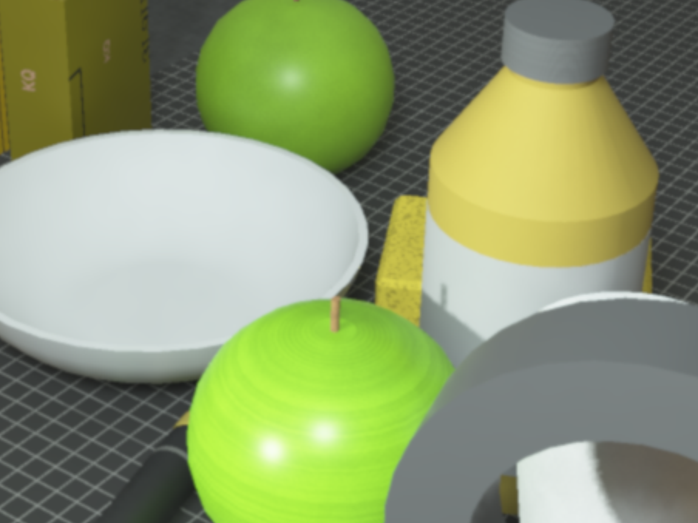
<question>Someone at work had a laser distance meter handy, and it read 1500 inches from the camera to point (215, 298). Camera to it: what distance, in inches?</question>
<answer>That 1500 inches doesn't fit this picture. I'd estimate 23.5 inches.</answer>
